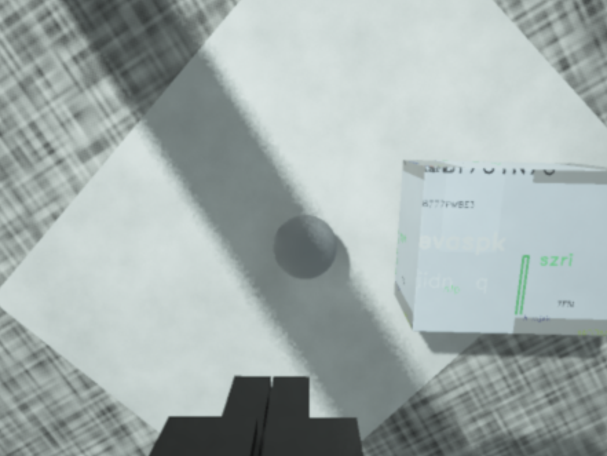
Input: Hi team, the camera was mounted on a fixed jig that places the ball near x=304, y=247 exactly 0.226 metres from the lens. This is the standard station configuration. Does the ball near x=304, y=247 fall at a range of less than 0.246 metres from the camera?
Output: Yes.
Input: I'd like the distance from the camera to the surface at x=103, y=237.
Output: 0.263 metres.
